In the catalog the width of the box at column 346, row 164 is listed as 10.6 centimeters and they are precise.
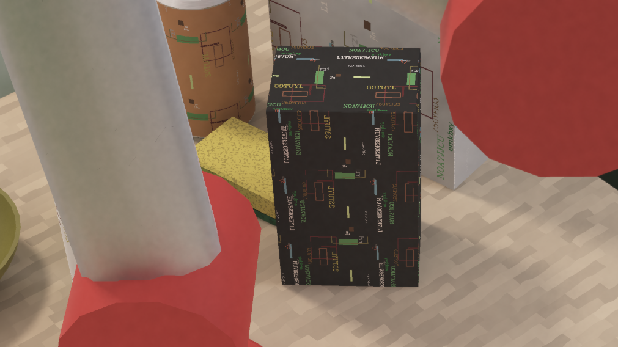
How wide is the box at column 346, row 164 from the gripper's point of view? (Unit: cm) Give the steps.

True size = 10.6 cm (your figure)
Answer: 10.6 cm
